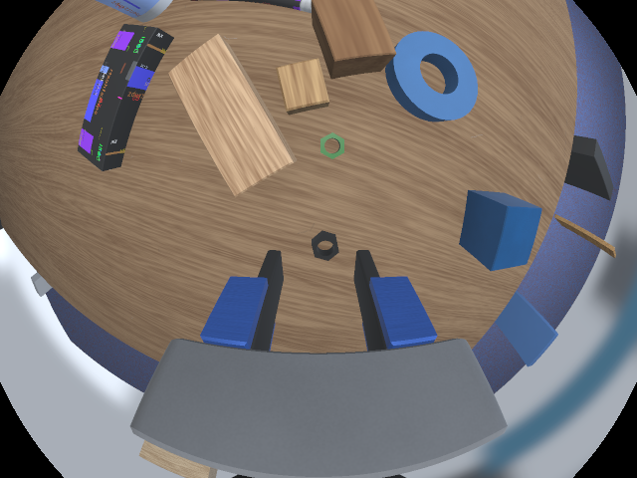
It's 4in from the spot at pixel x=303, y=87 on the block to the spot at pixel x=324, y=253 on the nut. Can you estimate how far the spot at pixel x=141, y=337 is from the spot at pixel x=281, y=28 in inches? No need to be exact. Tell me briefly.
Straight line: 14in.
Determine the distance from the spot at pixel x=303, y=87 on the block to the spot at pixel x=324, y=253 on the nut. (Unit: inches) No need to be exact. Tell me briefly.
I get 4in.
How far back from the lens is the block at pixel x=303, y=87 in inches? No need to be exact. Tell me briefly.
The camera is 4in from the block at pixel x=303, y=87.
